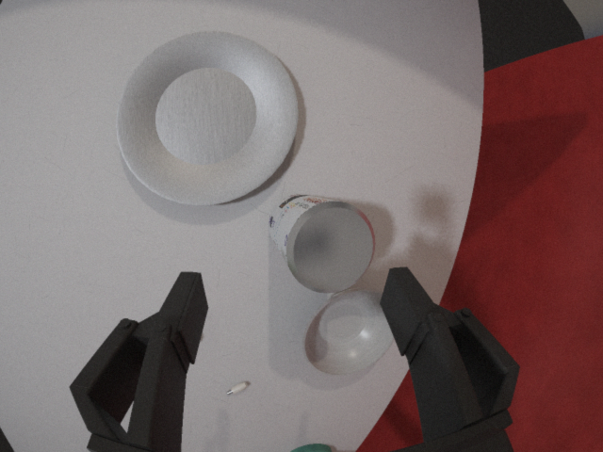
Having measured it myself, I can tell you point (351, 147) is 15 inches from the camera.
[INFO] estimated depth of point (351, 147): 15 inches
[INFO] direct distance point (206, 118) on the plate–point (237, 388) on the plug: 17 inches
